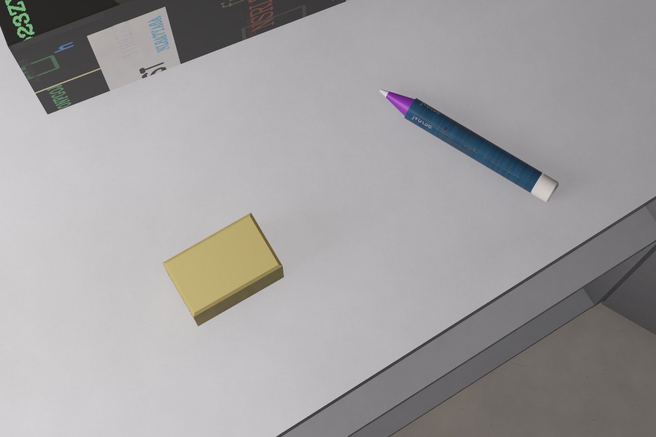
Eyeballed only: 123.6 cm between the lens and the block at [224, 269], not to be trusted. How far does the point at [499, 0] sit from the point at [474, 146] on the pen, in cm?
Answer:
7.6 cm
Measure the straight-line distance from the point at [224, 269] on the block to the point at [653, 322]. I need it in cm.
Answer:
62.5 cm
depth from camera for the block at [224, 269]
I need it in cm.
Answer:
71.3 cm
